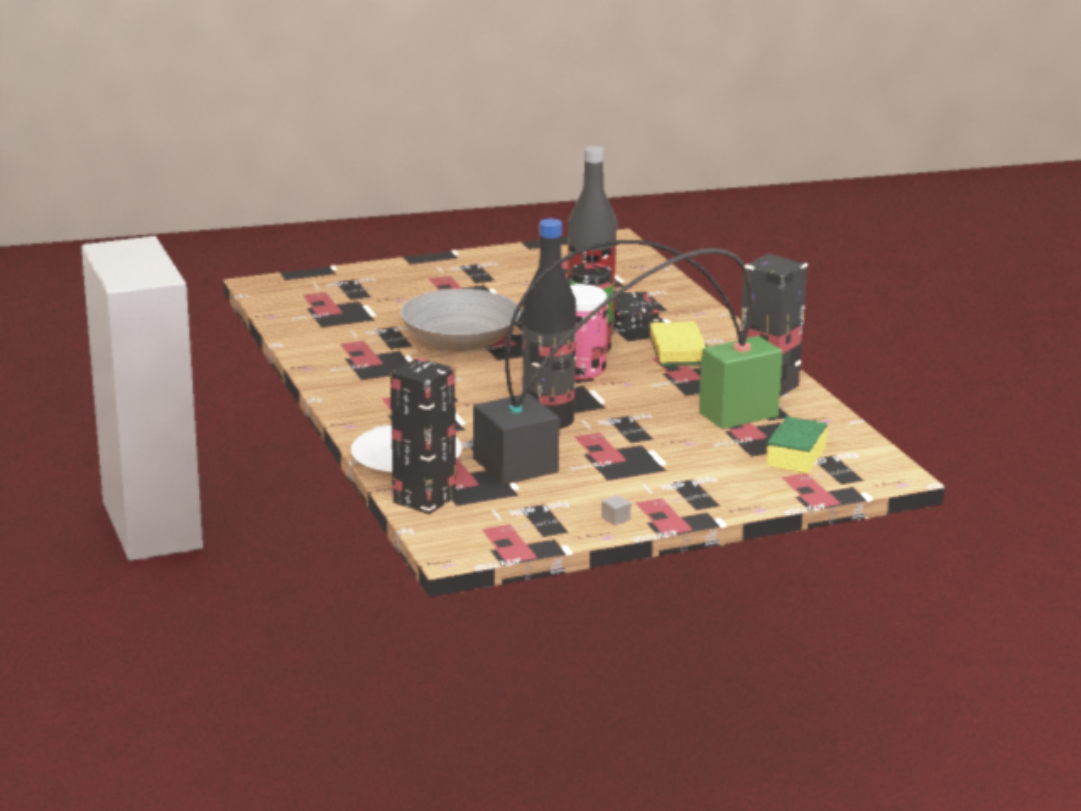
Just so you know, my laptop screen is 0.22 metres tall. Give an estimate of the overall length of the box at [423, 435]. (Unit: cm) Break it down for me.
Distance ≈ 281.2 cm
Edges: (423, 359), (423, 512)
Size in the image = 512 - 359 = 153 px
Focal length ≈ 2140 px
Real size = distance * size in the image / focal length = 281.2 * 153 / 2140 = 20.1 cm
